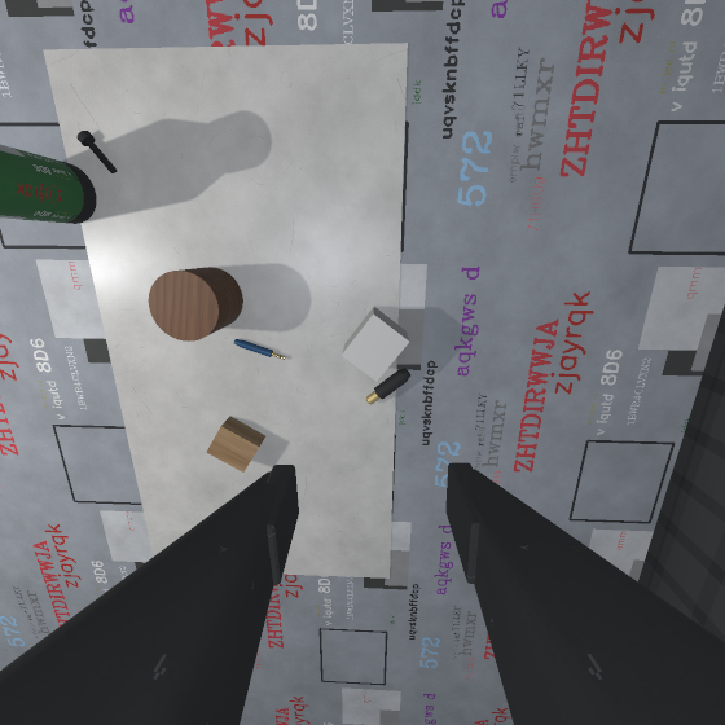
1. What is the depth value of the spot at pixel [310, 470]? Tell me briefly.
Depth: 40.5cm.
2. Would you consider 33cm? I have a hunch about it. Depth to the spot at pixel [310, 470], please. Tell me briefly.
Somewhere near 40.5cm.
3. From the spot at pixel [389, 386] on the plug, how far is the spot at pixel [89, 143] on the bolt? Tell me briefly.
About 33.6cm, straight-line.
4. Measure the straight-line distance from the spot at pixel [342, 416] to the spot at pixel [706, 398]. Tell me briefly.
About 38.7cm apart.
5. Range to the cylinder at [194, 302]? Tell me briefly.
Somewhere near 29.5cm.
